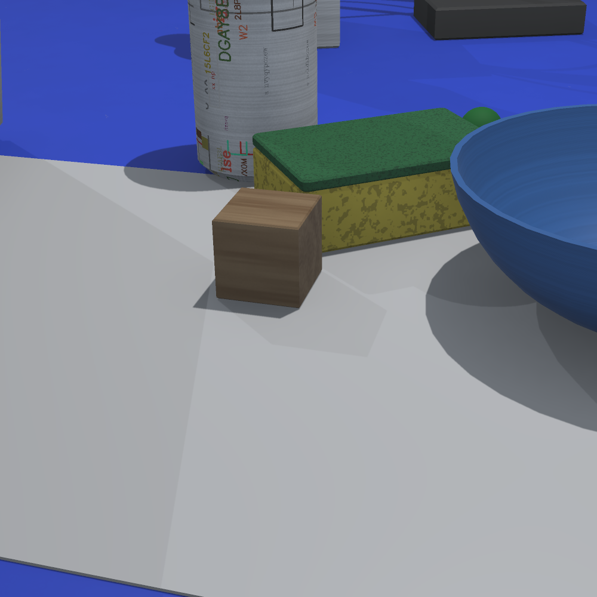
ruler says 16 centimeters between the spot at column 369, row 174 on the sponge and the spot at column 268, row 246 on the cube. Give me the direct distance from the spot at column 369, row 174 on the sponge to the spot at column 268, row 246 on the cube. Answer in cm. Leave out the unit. 16
